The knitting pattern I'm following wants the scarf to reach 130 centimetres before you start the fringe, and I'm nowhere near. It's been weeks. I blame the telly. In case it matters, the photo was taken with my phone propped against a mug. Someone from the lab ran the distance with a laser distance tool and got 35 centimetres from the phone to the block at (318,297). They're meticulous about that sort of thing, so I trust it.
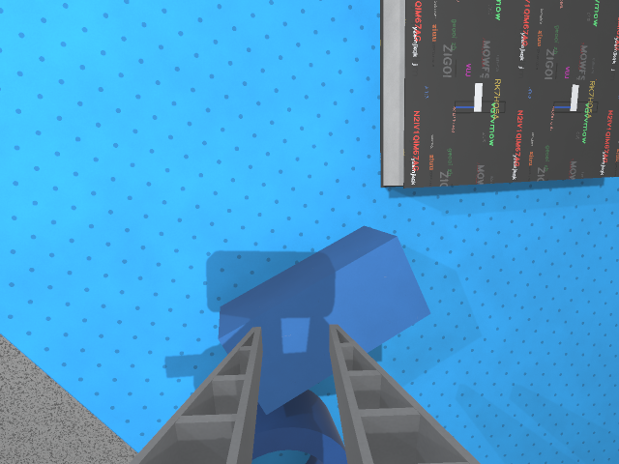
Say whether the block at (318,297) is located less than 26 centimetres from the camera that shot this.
No
